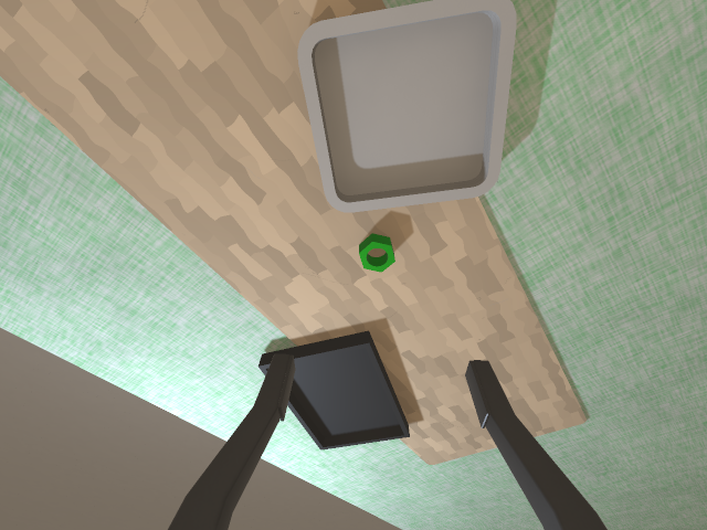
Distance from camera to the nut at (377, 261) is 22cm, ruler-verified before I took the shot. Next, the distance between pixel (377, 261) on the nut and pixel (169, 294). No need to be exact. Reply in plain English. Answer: It comes to 16cm.
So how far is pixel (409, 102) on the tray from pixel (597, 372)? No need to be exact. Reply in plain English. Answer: I get 29cm.
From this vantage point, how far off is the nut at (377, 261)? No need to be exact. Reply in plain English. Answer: That's 22cm.
